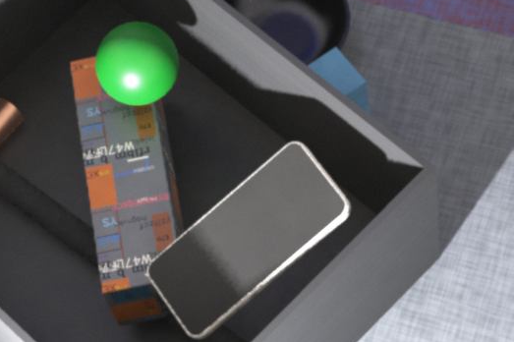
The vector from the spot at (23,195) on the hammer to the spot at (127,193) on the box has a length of 12 cm.
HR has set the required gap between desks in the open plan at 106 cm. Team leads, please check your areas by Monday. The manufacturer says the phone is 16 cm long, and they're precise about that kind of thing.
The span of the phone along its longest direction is 16 cm.
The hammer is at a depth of 162 cm.
